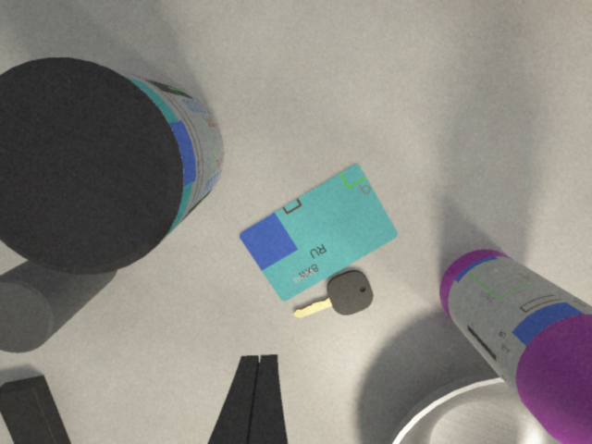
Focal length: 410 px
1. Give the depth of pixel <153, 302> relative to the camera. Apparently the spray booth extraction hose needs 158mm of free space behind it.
Roughly 266mm.
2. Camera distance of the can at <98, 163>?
About 136mm from the camera.
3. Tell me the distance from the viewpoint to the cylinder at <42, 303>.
Looks like 182mm.
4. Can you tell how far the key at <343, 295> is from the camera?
About 265mm from the camera.
